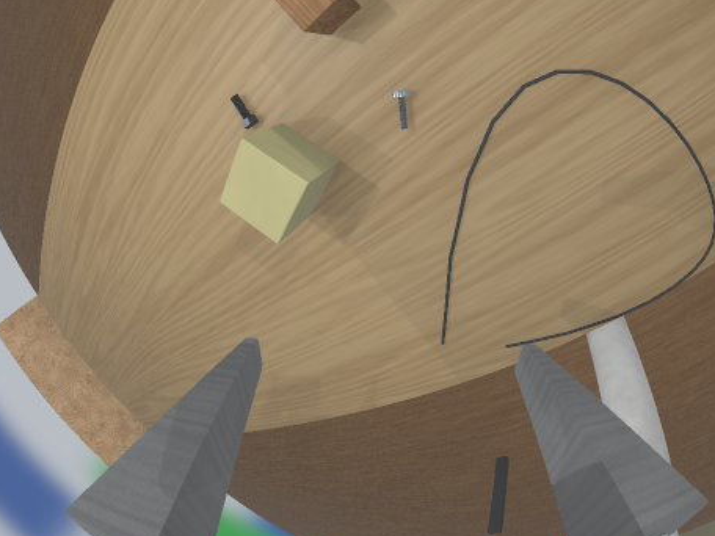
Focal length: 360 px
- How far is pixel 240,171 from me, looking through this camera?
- approximately 23.3 cm
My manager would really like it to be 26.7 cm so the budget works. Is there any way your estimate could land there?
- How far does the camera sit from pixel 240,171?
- approximately 23.3 cm
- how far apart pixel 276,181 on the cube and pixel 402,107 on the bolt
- approximately 9.8 cm
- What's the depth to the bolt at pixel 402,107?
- approximately 22.3 cm
